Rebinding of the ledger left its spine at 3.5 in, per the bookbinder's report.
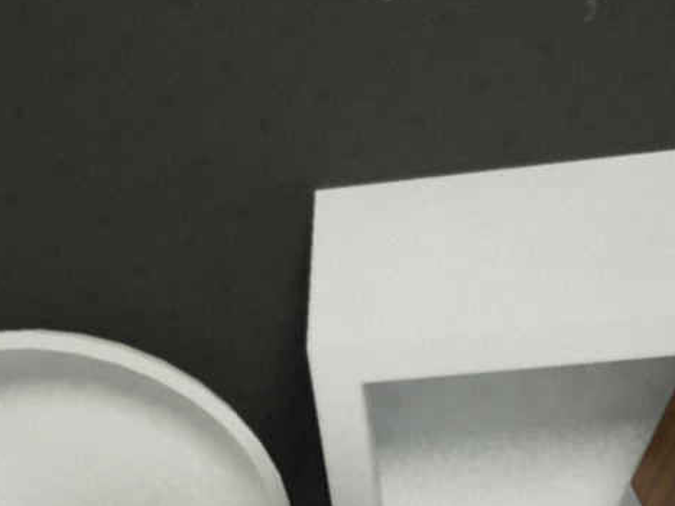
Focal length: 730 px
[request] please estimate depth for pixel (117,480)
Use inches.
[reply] Approx. 6 in
